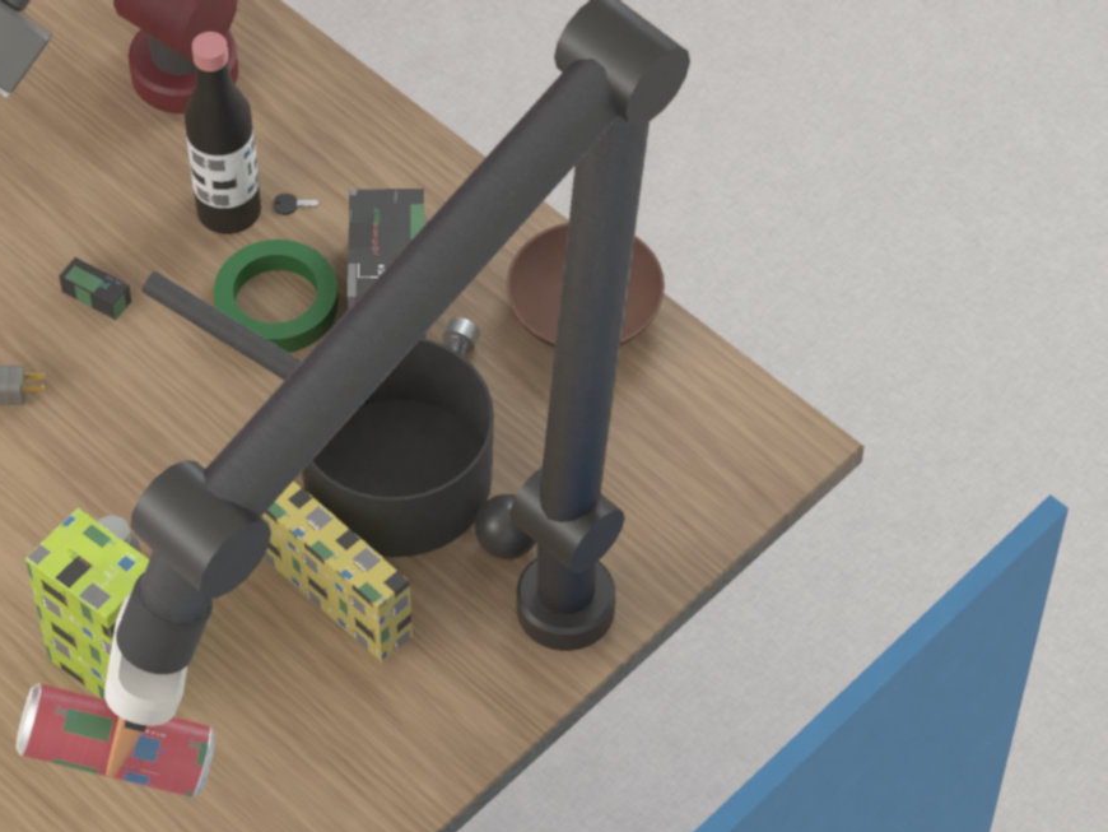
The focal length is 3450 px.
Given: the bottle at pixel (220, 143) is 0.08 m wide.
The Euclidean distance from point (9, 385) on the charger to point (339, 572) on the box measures 0.52 m.
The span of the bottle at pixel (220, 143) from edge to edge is 0.08 m.
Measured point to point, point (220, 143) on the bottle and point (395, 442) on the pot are 0.42 m apart.
